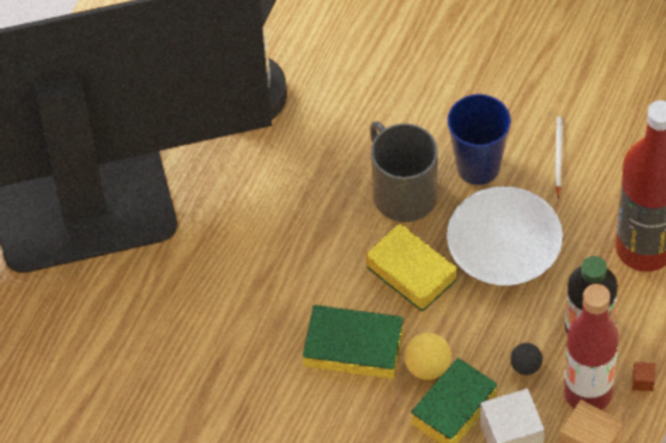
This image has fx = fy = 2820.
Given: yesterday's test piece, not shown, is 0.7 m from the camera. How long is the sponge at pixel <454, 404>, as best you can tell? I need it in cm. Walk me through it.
Distance from the camera ≈ 337.6 cm
Opposite edges: (428, 434), (480, 373)
Span in pixels = √((480 - 428)² + (434 - 373)²) = 80 px
True span = distance from the camera · span in pixels / focal length = 337.6 · 80 / 2820 = 9.6 cm
